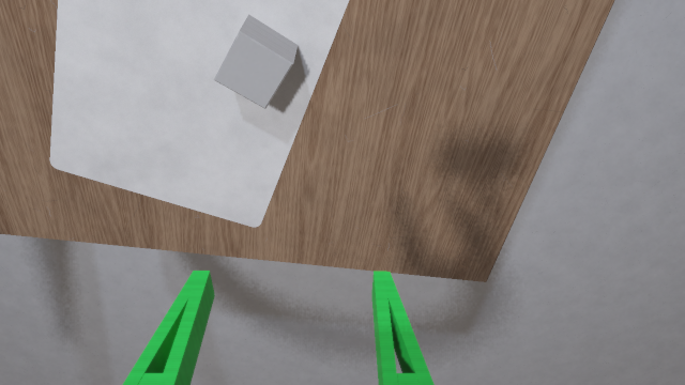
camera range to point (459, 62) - 0.422 metres.
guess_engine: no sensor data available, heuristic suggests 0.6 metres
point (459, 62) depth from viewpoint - 0.422 metres.
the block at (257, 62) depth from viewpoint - 0.372 metres.
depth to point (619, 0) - 0.985 metres.
